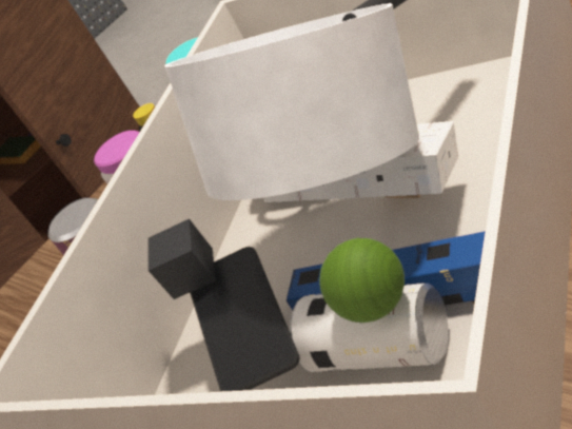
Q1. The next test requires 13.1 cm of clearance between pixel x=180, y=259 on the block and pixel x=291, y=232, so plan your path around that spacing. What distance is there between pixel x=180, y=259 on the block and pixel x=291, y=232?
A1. 20.2 cm

